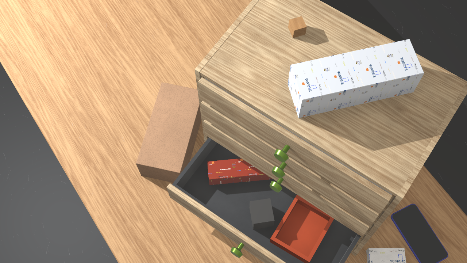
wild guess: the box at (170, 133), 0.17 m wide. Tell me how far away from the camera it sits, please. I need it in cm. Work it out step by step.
True size ≈ 12.3 cm
Opposite edges: (147, 125), (195, 140)
Size in the image = sqrt((195 - 147)^2 + (140 - 125)^2) = 50 px
Focal length ≈ 590 px
Depth = focal length * true size / size in the image = 590 * 12.3 / 50 = 145.1 cm
